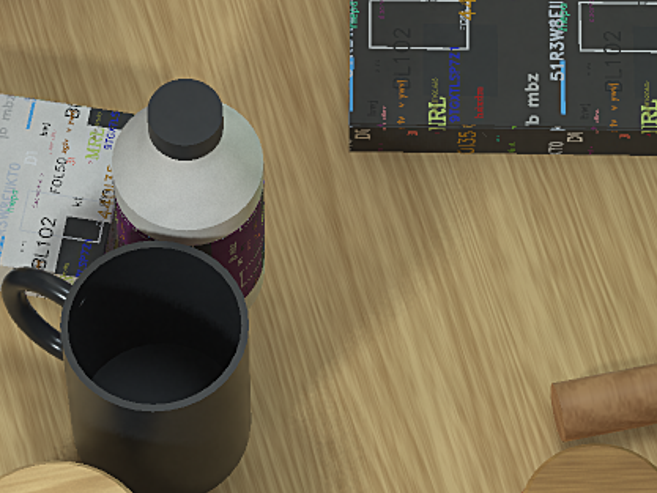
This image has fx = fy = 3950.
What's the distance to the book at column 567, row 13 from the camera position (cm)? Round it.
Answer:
171cm
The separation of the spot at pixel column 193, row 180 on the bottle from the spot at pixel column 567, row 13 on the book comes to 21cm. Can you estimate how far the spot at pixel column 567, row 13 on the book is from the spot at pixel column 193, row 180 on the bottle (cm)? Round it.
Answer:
21cm
